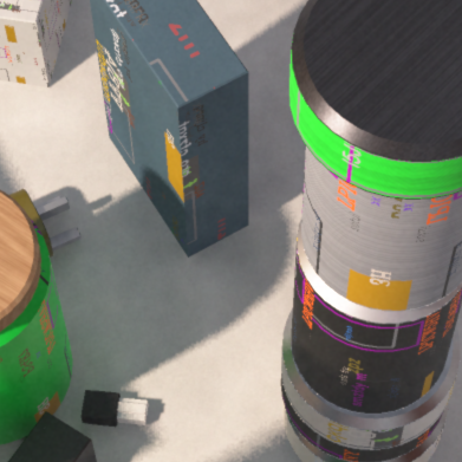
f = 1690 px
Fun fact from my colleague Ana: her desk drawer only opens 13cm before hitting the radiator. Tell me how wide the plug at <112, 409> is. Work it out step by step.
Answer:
Depth: about 88.8 cm
Edges: (113, 425), (116, 392)
Size in pixels = sqrt((116 - 113)^2 + (425 - 392)^2) = 33 px
True size = depth * size in pixels / focal length = 88.8 * 33 / 1690 = 1.7 cm
